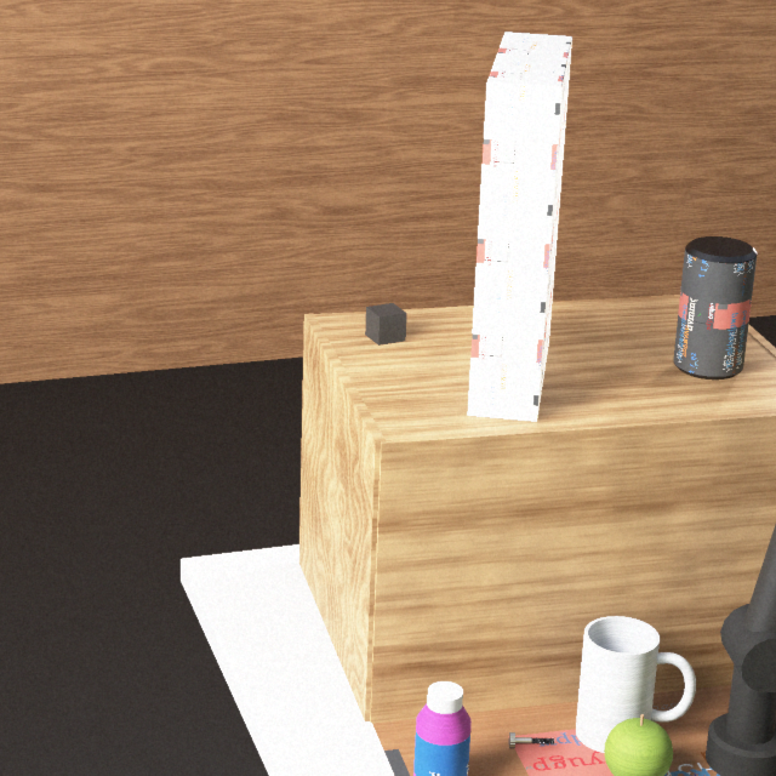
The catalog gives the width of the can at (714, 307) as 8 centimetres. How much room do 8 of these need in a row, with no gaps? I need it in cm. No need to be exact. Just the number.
64
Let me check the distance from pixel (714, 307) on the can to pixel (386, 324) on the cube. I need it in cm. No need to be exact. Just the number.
38
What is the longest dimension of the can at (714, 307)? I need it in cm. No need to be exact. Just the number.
16
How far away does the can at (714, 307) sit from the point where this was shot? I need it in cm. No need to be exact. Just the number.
213
